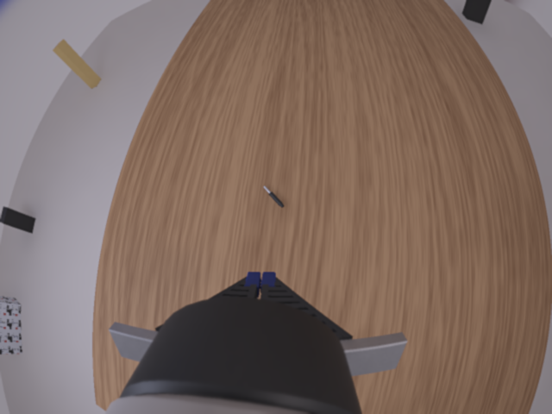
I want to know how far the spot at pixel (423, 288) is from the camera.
It's roughly 32.1 centimetres from the lens.
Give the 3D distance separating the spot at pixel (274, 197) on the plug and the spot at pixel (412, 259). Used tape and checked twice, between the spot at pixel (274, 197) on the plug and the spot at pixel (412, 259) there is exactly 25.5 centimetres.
I get 25.5 centimetres.
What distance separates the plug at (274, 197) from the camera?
The camera is 40.7 centimetres from the plug at (274, 197).
